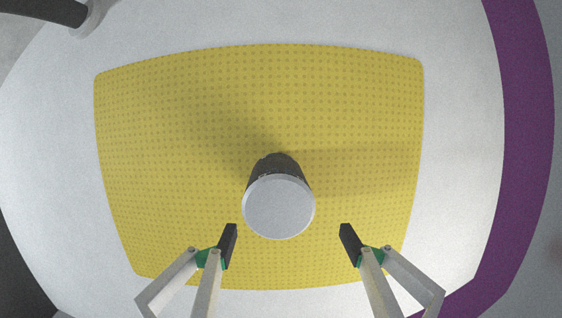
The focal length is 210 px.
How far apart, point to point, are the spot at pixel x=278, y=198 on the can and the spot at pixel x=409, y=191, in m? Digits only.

0.265

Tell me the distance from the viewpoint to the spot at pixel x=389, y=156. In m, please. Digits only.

0.306

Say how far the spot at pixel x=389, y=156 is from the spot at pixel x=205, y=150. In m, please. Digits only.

0.285

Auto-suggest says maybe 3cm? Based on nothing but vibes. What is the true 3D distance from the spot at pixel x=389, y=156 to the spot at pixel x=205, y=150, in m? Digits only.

0.285

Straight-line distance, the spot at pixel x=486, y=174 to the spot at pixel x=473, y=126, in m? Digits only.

0.143

